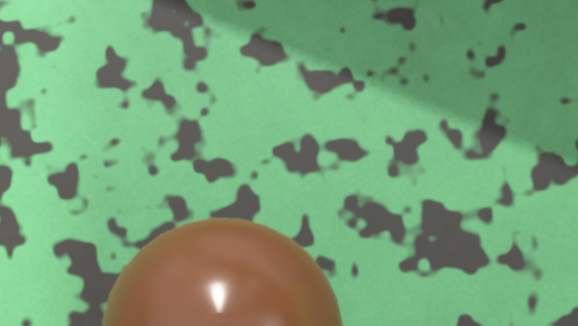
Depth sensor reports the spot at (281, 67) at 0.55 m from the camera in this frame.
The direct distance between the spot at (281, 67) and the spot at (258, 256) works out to 0.075 m.
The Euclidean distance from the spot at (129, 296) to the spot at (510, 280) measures 0.101 m.
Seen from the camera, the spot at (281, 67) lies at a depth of 0.55 m.
